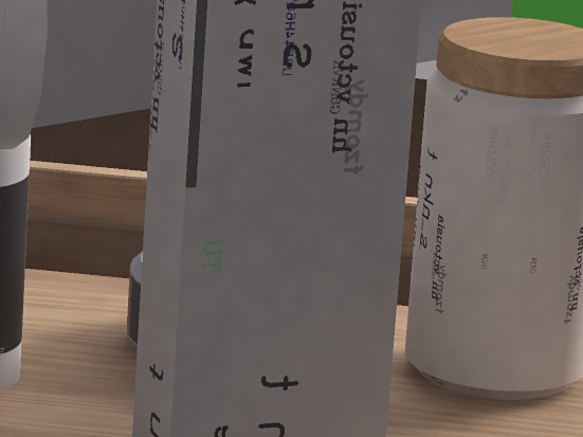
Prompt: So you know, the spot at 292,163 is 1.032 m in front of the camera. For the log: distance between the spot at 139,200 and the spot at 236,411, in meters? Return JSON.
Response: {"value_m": 0.358}

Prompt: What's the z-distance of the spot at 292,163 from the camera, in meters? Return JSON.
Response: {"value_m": 1.032}

